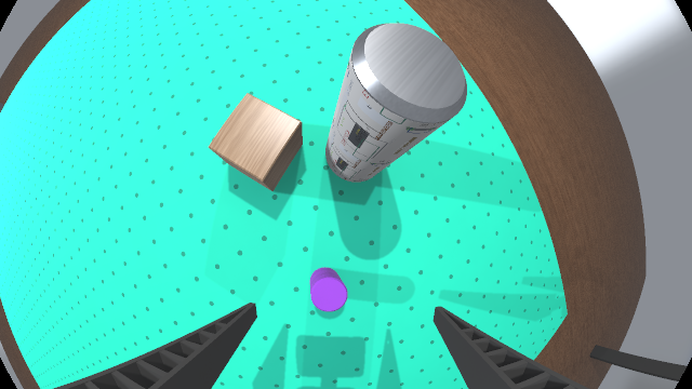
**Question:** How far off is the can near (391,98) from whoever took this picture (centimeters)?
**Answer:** Seen from the camera, the can near (391,98) lies at a depth of 7.8 centimetres.

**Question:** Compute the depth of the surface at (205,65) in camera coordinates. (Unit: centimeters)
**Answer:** Measured from the camera, the surface at (205,65) is 20 centimetres away.

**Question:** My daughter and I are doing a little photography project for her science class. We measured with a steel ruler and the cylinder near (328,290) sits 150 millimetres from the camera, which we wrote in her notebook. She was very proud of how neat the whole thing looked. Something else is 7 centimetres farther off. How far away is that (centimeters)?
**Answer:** That would be 22 centimetres.

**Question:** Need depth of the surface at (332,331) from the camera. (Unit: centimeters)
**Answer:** Relative to the camera, the surface at (332,331) sits at a depth of 18.5 centimetres.

